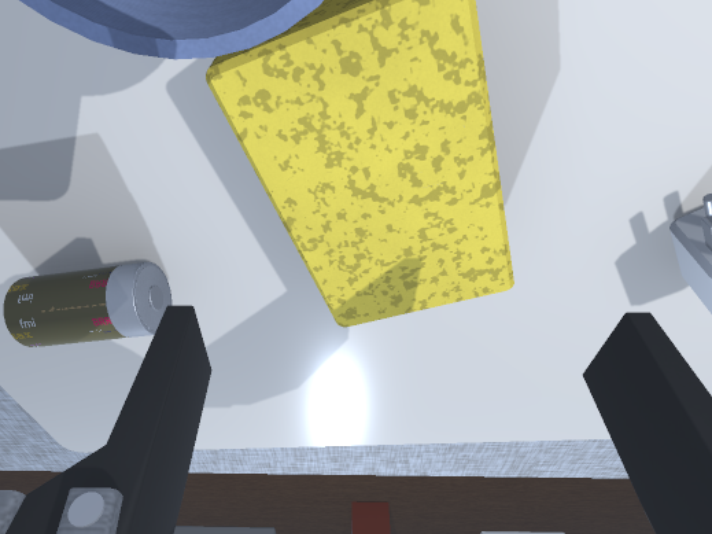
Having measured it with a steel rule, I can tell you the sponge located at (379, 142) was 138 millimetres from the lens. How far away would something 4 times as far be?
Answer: 552 millimetres
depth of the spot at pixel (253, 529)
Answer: 2462 millimetres
